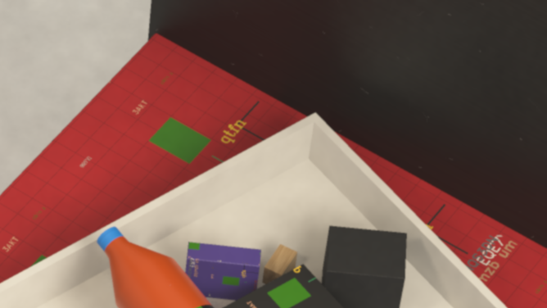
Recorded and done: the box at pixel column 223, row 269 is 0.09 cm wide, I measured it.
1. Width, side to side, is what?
0.09 cm can't be right. It looks like about 0.09 metres.
